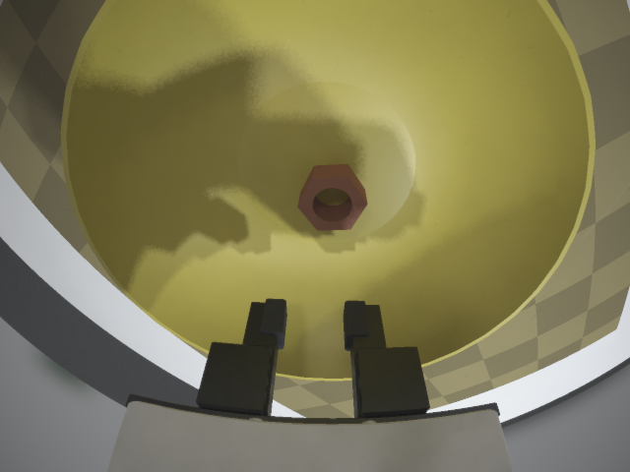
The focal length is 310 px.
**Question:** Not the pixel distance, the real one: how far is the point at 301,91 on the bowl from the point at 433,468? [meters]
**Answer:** 0.136

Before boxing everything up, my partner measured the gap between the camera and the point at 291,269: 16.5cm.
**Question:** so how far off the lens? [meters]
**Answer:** 0.165

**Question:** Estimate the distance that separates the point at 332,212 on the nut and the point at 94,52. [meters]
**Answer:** 0.114

